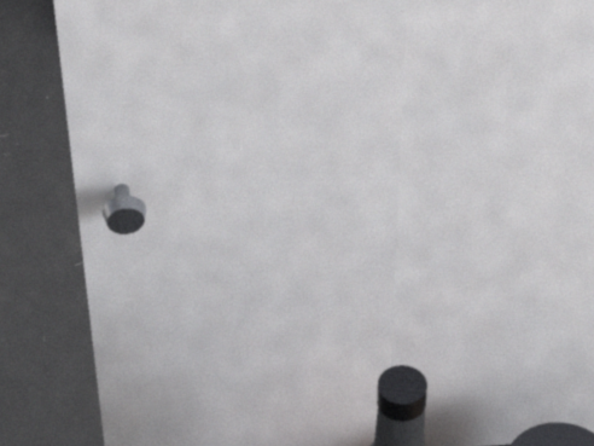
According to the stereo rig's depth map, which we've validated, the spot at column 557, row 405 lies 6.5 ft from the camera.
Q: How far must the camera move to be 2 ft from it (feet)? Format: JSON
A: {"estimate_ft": 4.5}
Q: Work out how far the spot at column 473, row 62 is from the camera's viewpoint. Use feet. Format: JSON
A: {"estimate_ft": 5.5}
